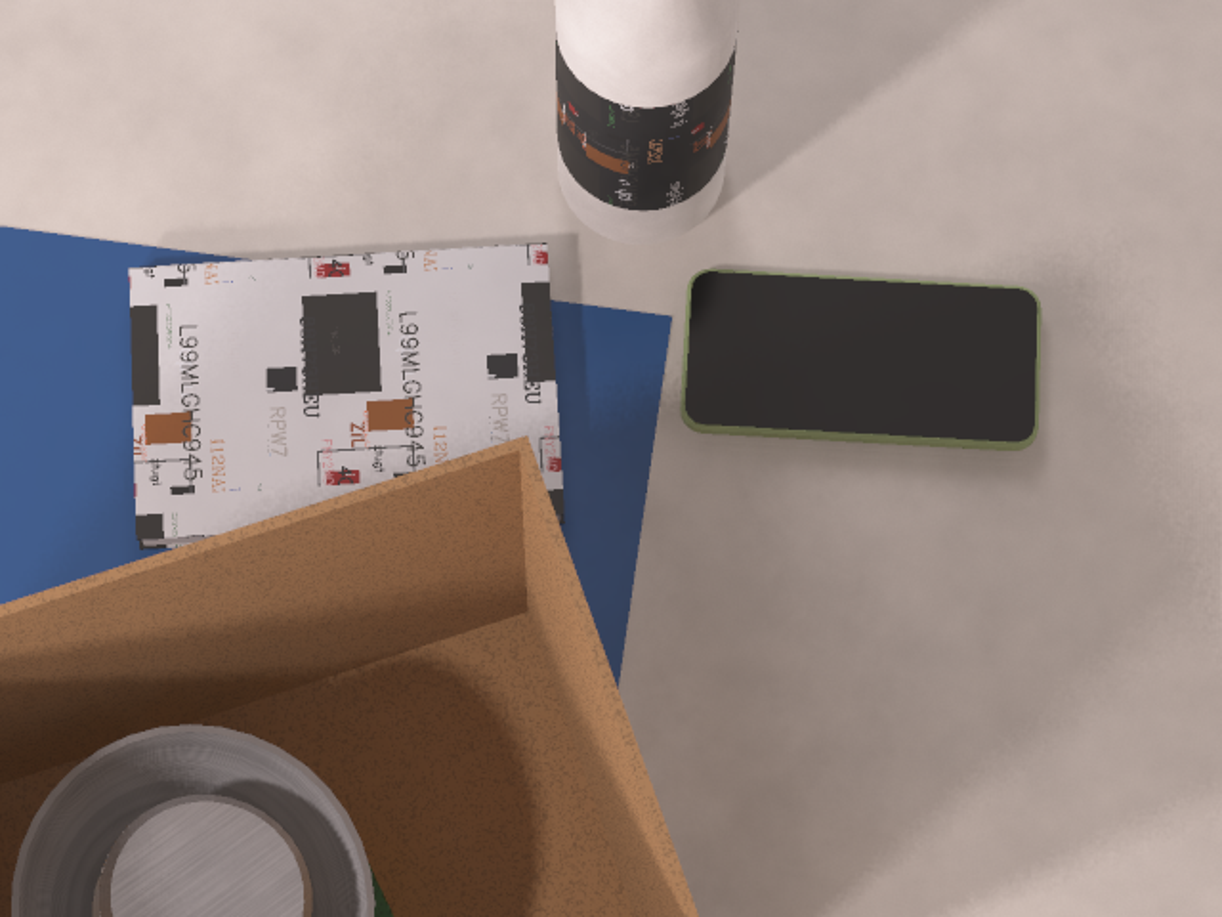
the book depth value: 163 cm
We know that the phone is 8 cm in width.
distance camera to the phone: 170 cm
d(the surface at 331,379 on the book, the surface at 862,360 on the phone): 24 cm
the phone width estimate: 8 cm
